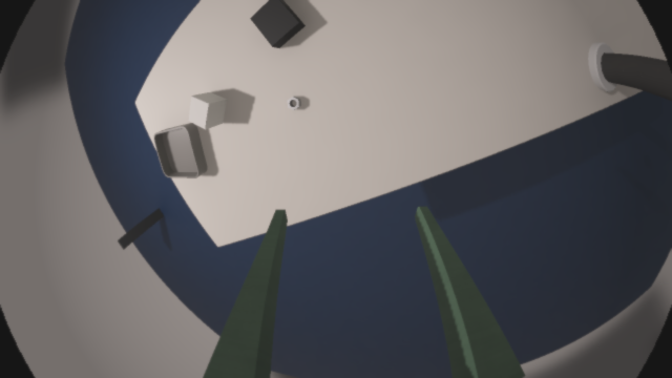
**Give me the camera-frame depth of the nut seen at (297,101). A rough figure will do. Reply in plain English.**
Its depth is about 13 inches.

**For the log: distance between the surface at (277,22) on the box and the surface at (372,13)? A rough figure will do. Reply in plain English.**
Around 5 inches, point to point.

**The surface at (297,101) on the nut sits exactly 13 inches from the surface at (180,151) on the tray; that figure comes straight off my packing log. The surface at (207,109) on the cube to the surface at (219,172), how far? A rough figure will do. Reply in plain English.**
I get 6 inches.

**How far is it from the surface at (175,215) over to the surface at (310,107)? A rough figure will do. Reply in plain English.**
82 inches

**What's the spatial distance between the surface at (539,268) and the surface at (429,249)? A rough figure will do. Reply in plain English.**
Straight line: 69 inches.

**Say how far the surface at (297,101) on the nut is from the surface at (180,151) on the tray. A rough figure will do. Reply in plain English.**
Straight line: 13 inches.

